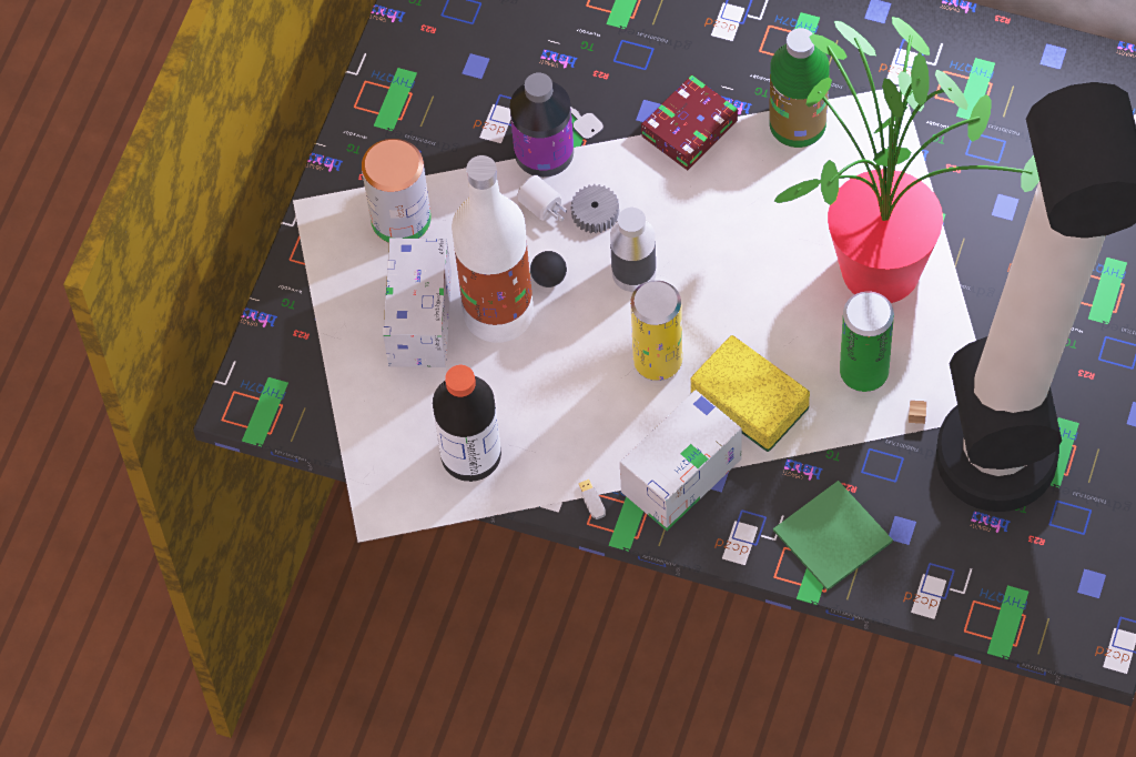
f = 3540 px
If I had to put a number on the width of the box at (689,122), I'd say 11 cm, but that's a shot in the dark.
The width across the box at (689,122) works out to 9 cm.
